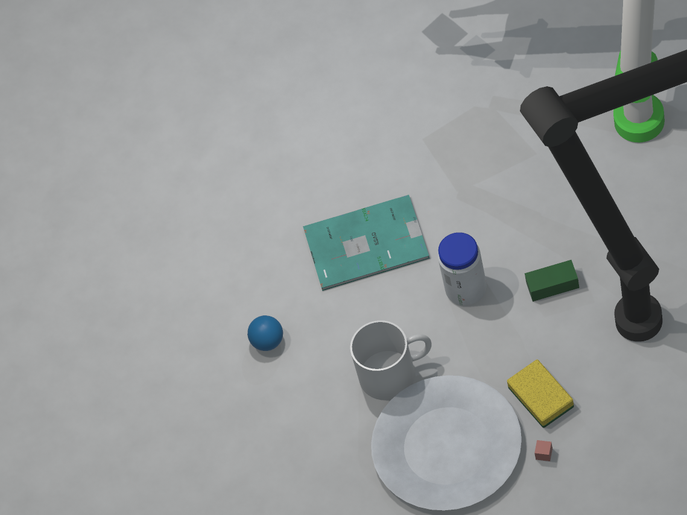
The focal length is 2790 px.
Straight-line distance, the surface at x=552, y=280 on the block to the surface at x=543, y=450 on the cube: 0.3 m.
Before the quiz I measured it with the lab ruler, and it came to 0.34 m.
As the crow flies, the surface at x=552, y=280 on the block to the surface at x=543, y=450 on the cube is 0.34 m.
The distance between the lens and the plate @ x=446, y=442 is 4.94 m.
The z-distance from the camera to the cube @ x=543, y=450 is 4.88 m.
